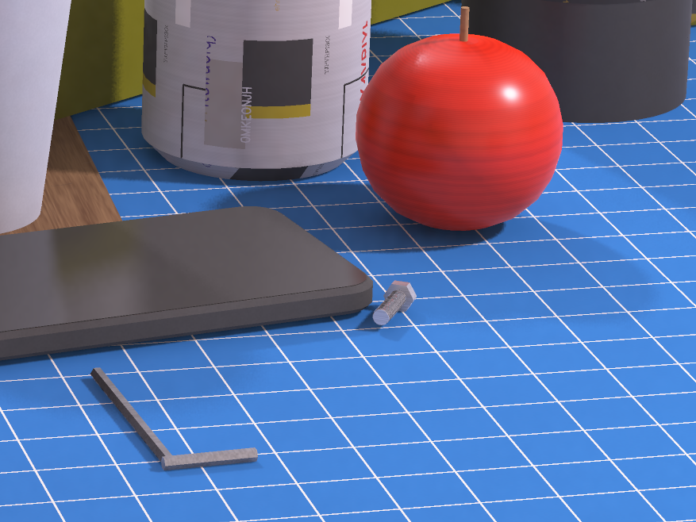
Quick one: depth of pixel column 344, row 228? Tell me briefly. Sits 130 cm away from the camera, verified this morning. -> The stated value is 130 cm.
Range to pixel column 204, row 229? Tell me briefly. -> The camera is 126 cm from pixel column 204, row 229.
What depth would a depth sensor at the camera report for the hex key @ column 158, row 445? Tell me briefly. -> 112 cm from the camera.
